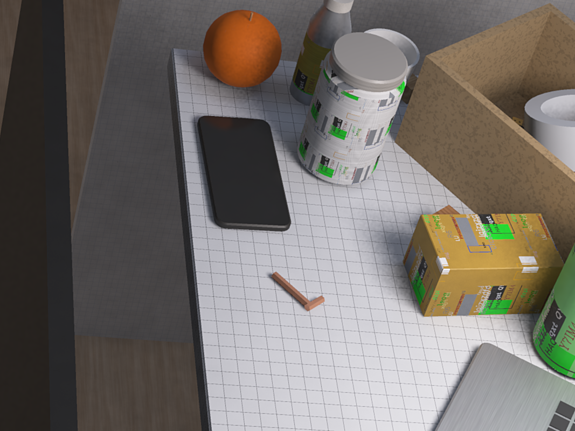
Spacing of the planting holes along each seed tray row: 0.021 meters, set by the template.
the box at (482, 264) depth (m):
1.7
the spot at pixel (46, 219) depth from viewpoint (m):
1.46
